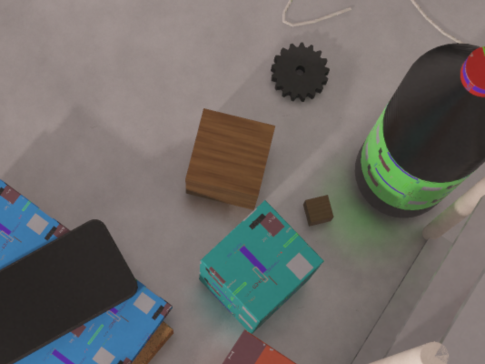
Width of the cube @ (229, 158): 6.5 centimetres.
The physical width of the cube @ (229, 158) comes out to 6.5 centimetres.
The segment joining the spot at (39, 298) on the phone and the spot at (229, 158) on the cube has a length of 20.3 centimetres.
